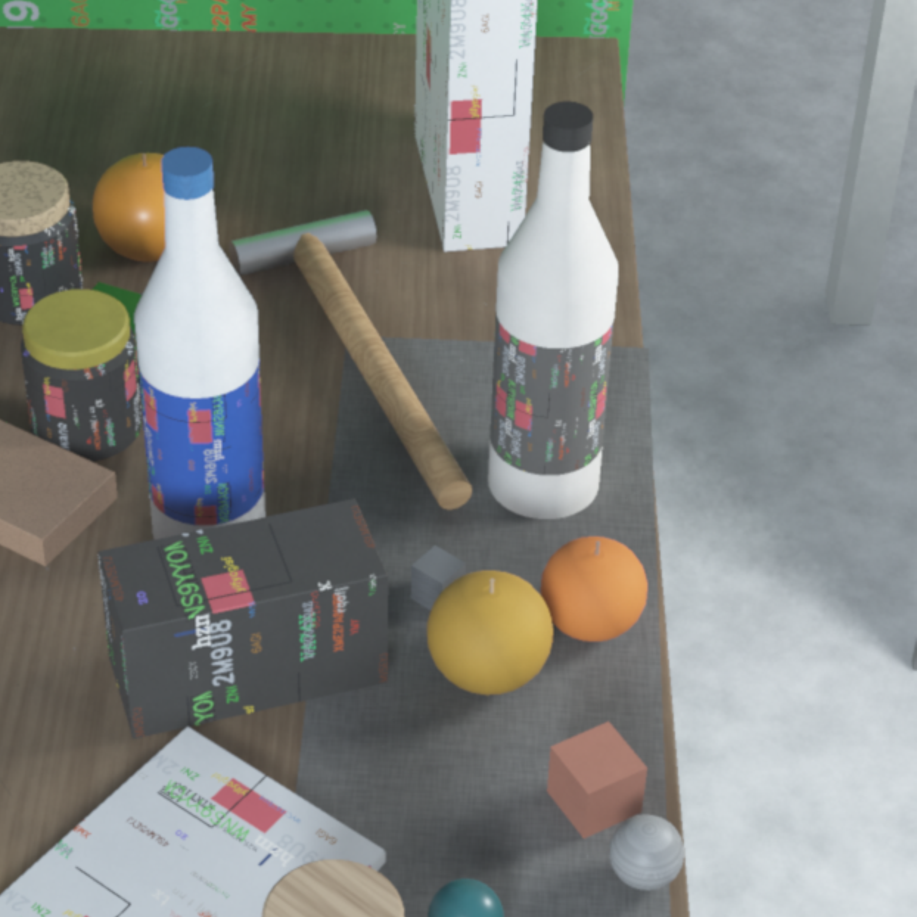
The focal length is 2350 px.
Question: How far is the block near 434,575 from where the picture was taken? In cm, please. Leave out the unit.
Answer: 151

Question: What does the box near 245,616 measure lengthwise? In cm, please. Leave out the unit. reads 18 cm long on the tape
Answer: 18

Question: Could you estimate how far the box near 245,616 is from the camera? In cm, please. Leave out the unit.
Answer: 144

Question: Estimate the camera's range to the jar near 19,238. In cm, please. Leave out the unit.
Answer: 174

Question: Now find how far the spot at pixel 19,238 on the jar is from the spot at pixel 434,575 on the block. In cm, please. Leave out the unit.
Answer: 43

